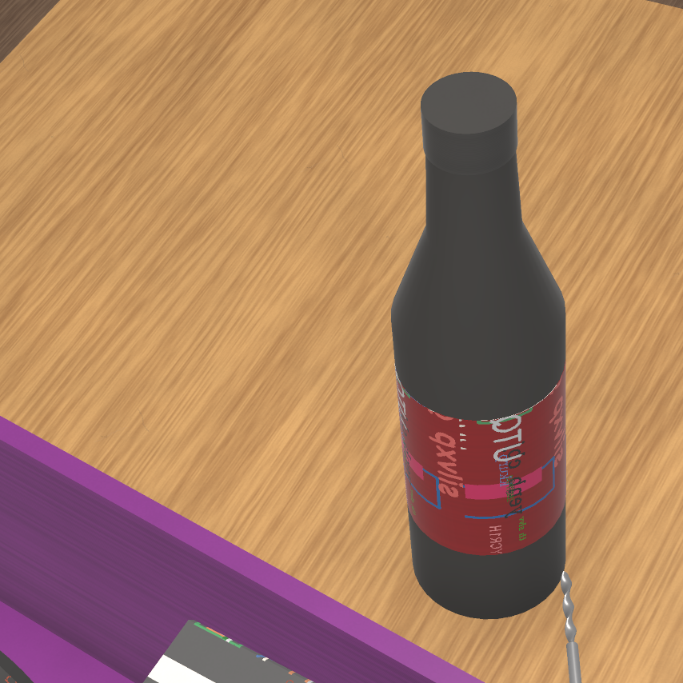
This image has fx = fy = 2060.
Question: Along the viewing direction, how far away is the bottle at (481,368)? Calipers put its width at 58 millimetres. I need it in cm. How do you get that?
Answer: Physical size = 5.8 cm (from the question)
Edge pixels: (394, 346), (565, 344)
Size in the image = √((565 − 394)² + (346 − 344)²) = 171 px
Depth = focal length × physical size / size in the image = 2060 × 5.8 / 171 = 69.9 cm
